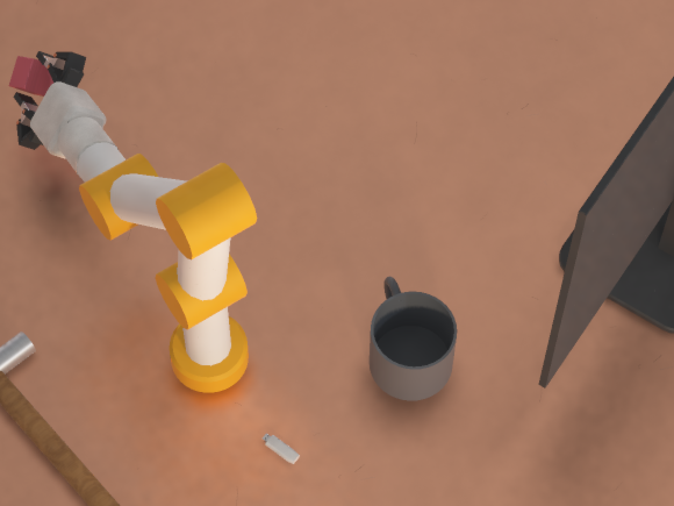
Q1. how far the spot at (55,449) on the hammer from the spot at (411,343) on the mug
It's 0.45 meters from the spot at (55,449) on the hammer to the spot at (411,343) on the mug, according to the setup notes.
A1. 0.45 meters.

